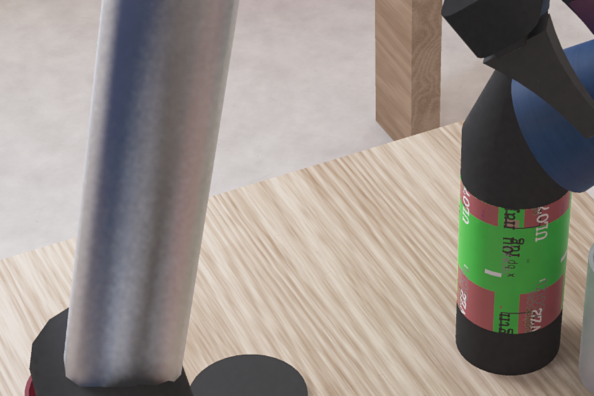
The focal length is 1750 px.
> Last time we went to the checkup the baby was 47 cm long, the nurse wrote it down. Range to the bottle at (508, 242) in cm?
117.8
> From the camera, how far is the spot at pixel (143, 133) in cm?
84.9
